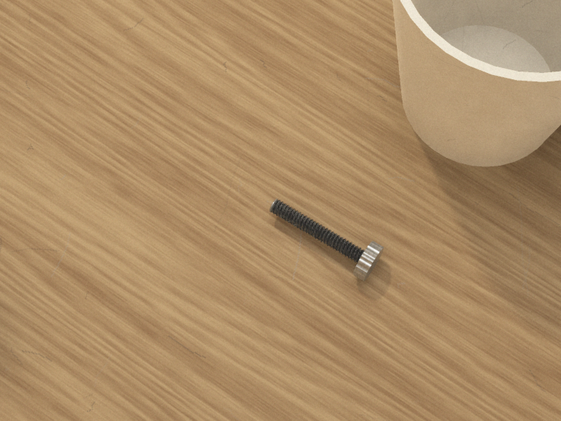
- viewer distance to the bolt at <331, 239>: 0.426 metres
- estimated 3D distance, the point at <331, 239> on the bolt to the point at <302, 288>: 0.021 metres
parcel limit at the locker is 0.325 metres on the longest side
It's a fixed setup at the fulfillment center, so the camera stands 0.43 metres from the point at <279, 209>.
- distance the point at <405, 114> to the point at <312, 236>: 0.065 metres
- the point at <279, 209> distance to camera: 0.43 metres
